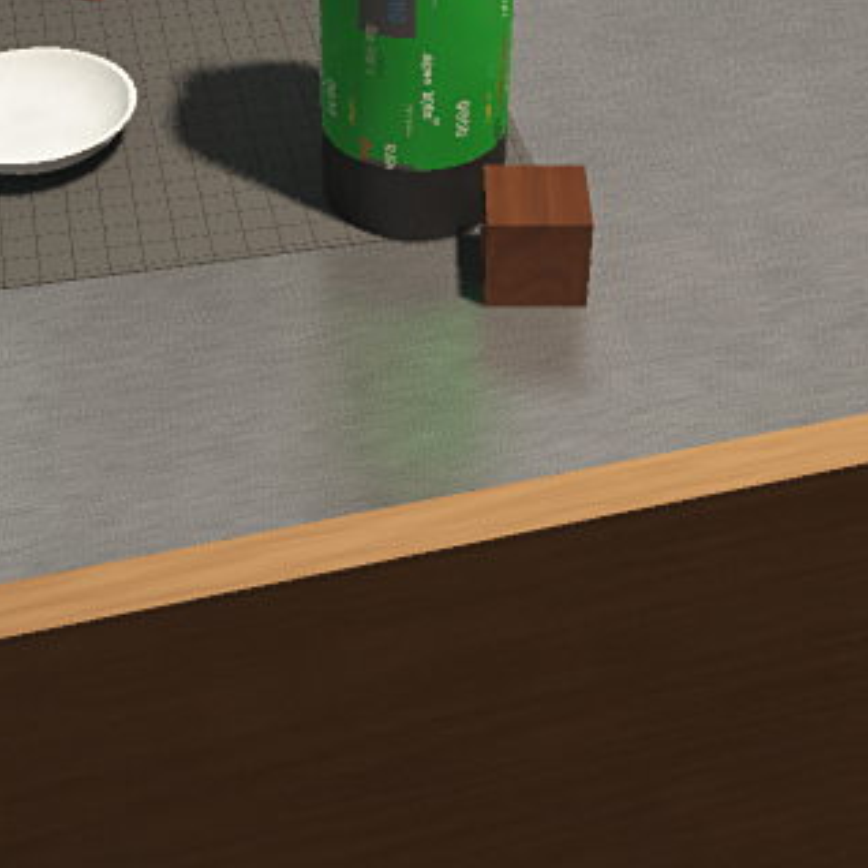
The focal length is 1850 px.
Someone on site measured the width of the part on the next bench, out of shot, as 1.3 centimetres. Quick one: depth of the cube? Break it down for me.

Actual size ≈ 4.7 cm
Opposite edges: (481, 236), (590, 236)
Size in pixels = 590 - 481 = 109 px
Depth = focal length * actual size / size in pixels = 1850 * 4.7 / 109 = 79.8 cm
